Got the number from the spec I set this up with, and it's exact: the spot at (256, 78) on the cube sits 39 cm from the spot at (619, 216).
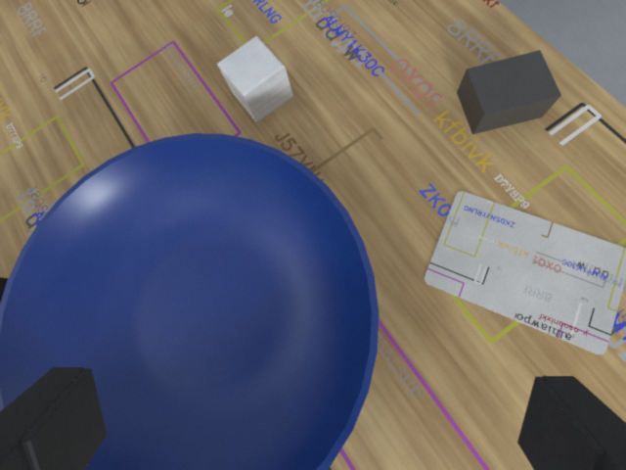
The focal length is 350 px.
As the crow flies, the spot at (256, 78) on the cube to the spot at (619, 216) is 39 cm.
